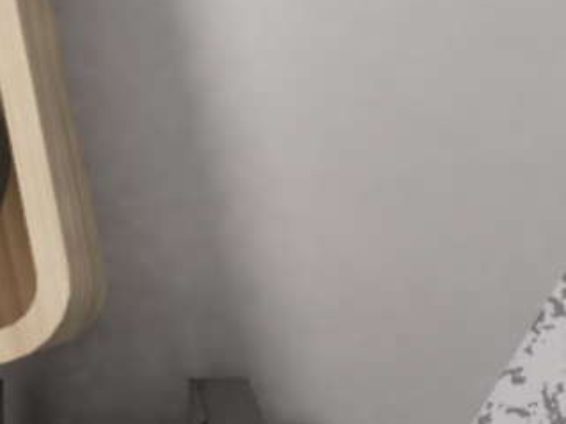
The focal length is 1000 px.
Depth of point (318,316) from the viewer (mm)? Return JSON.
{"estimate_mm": 190}
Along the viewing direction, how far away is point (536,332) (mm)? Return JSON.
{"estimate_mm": 191}
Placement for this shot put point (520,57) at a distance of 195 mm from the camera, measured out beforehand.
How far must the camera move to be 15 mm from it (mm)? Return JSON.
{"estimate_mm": 180}
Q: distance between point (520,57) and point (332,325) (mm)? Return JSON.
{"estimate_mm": 61}
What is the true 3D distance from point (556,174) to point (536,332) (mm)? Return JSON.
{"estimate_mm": 29}
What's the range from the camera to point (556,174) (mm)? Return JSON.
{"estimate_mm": 194}
